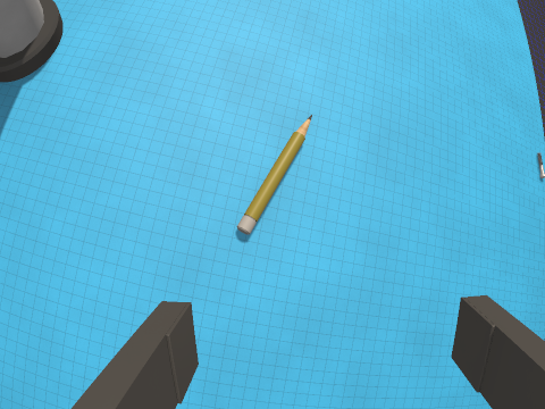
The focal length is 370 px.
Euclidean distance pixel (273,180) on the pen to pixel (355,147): 8.5 cm
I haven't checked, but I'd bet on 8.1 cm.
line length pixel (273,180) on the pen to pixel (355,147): 8.5 cm
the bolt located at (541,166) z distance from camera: 35.3 cm
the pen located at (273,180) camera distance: 27.1 cm
